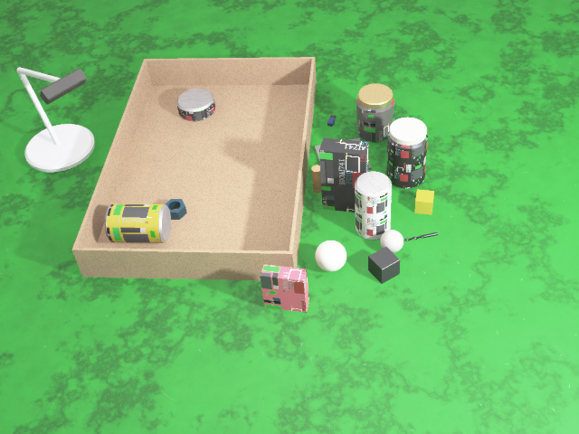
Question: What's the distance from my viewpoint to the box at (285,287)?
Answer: Approx. 1.33 m.

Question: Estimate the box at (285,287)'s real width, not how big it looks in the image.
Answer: Approx. 0.08 m.

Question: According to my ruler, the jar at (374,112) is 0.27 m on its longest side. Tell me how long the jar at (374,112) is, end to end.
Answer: 0.27 m.

